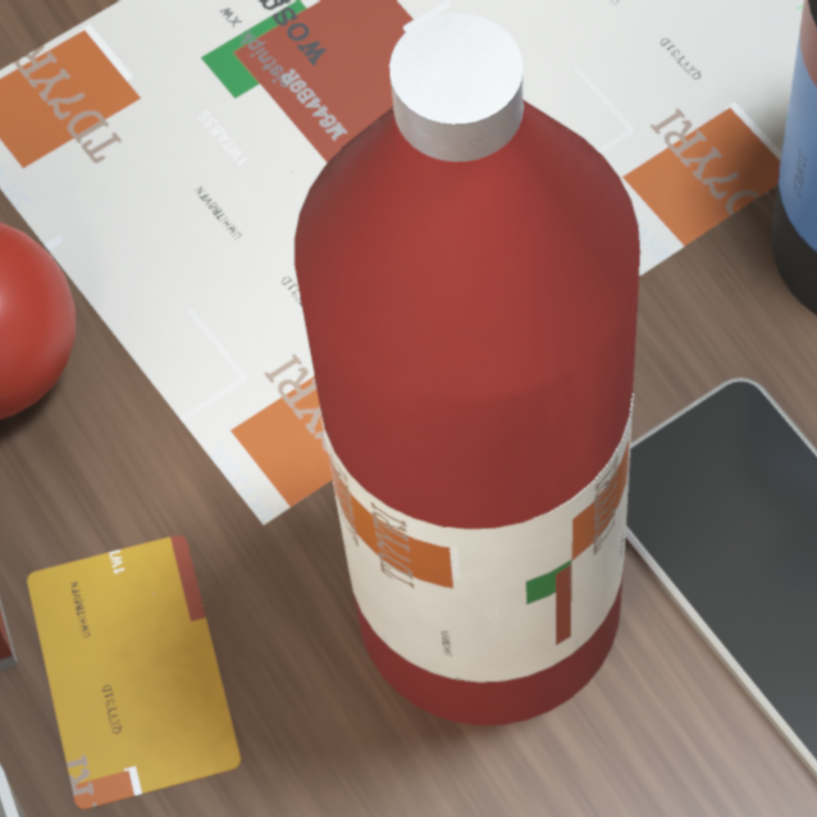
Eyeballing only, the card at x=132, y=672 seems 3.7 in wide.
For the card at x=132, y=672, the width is 2.1 in.
